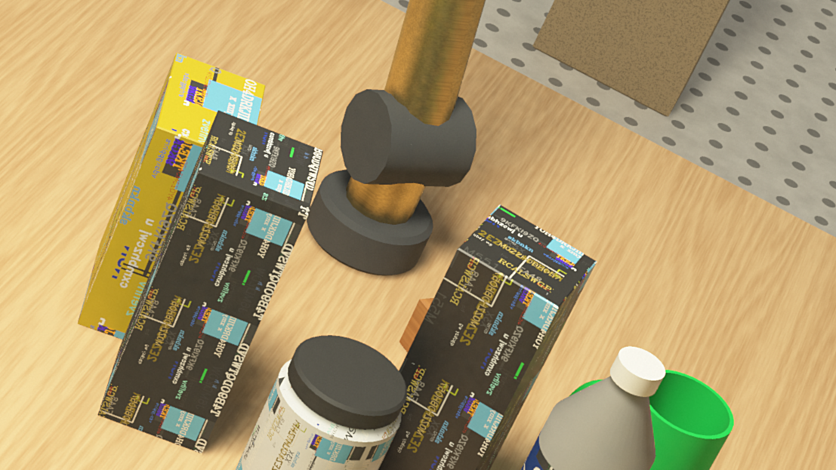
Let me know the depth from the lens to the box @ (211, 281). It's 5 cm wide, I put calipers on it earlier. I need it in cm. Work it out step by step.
Real size ~ 5.0 cm (as stated)
Edges: (155, 260), (267, 306)
Apparent size = sqrt((267 - 155)**2 + (306 - 260)**2) = 121 px
Focal length ~ 2850 px
Depth = focal length * real size / apparent size = 2850 * 5.0 / 121 = 117.8 cm
